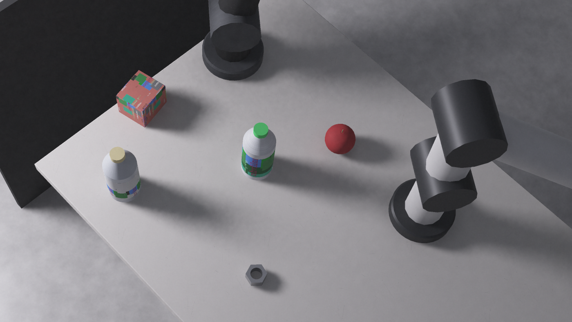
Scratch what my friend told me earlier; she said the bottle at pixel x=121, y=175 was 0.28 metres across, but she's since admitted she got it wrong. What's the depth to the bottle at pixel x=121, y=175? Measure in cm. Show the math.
Physical span ≈ 6.7 cm
Edge pixels: (105, 177), (138, 171)
Span in the image = √((138 - 105)² + (177 - 171)²) = 34 px
Focal length ≈ 810 px
Depth = focal length × physical span / span in the image = 810 × 6.7 / 34 = 159.6 cm
